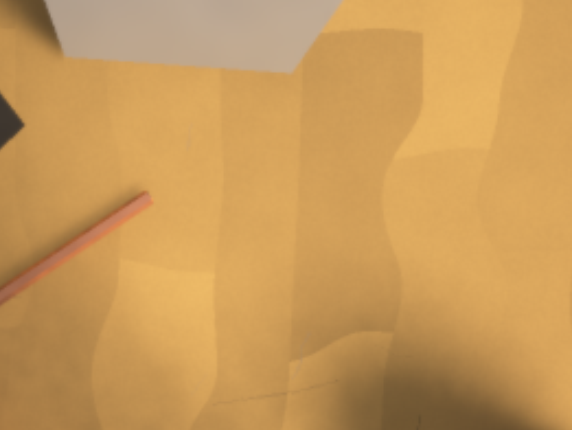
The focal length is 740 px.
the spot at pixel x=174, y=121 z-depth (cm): 14.9
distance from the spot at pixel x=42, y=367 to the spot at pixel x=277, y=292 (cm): 4.9
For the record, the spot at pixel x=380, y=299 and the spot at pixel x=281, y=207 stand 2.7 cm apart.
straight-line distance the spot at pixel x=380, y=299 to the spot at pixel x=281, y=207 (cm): 2.7
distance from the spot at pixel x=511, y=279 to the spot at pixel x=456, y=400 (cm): 2.6
